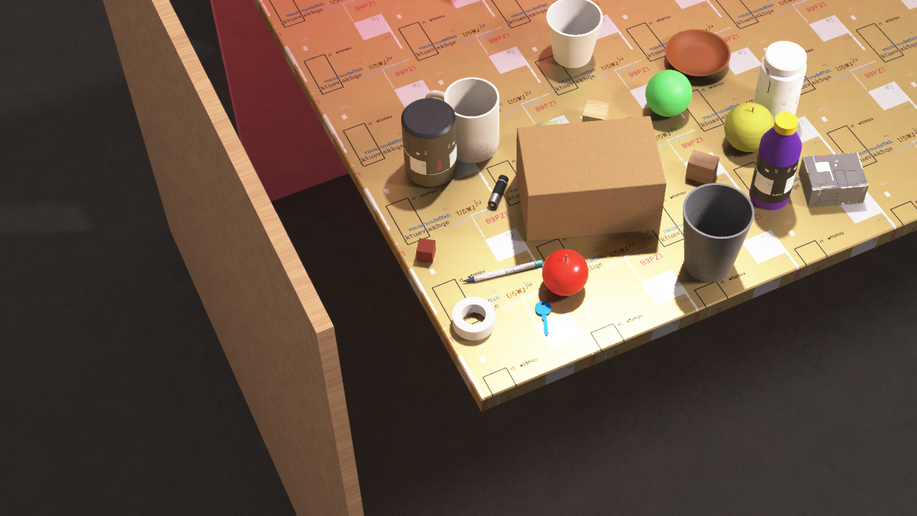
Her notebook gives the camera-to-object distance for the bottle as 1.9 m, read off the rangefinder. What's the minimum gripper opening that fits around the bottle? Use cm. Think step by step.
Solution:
Distance = 190.0 cm (as stated)
Opposite edges: (757, 156), (797, 165)
Size in pixels = sqrt((797 - 757)^2 + (165 - 156)^2) = 41 px
Focal length ≈ 1460 px
True size = distance * size in pixels / focal length = 190.0 * 41 / 1460 = 5.3 cm
